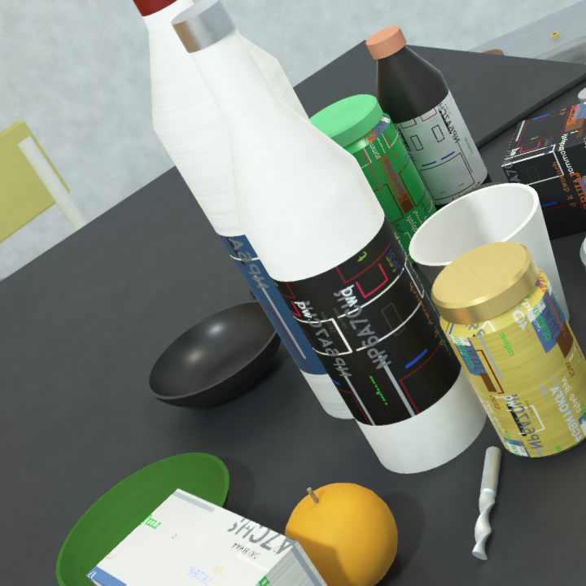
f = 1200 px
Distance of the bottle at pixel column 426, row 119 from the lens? roughly 0.957m
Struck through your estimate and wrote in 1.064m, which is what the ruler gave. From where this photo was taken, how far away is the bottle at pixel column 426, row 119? 1.064m
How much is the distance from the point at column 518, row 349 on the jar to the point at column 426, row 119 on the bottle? roughly 0.397m
